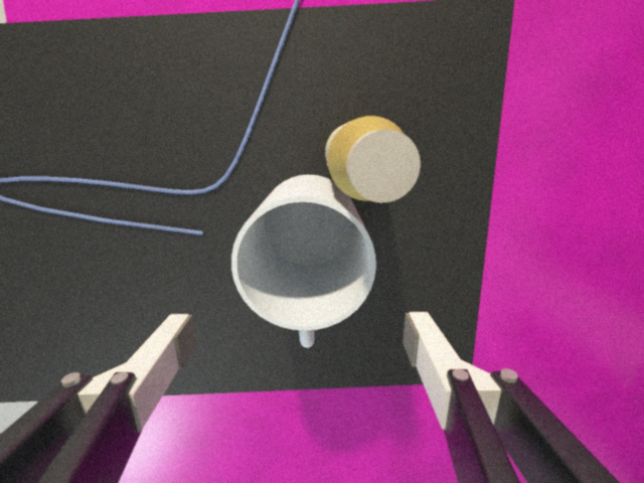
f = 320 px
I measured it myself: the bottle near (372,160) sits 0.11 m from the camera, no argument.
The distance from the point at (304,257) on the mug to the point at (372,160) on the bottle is 0.139 m.
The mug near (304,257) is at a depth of 0.24 m.
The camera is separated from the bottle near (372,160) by 0.11 m.
